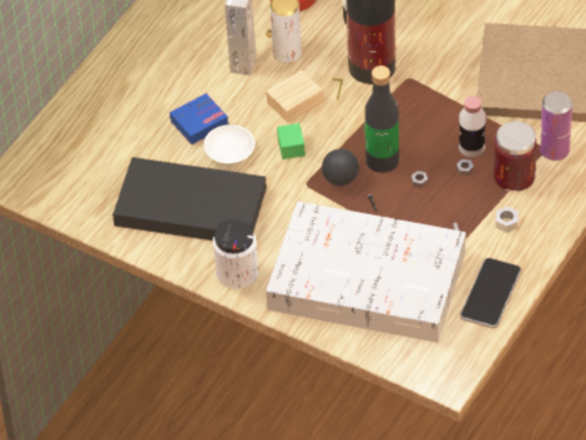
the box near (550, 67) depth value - 5.22 m
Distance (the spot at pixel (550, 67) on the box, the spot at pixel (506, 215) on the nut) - 0.34 m
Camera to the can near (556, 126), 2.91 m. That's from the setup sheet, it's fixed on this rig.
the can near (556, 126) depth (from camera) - 2.91 m
